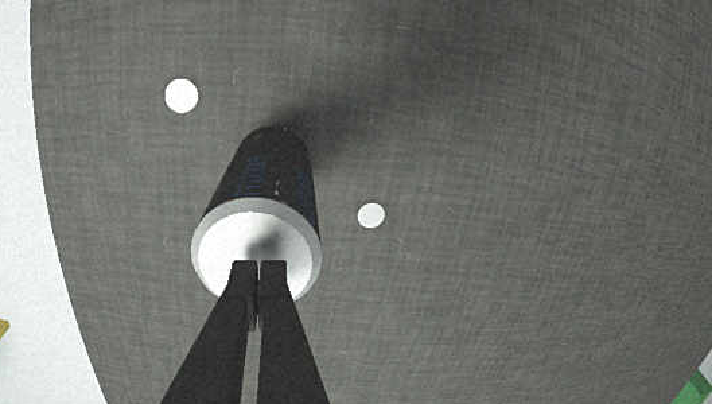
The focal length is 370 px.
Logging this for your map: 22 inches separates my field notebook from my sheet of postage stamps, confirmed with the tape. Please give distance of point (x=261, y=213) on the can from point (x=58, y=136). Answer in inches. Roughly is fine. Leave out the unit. 9
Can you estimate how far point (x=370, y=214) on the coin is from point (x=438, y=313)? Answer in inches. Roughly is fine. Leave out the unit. 5
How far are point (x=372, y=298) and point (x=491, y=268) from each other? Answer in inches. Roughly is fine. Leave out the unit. 5
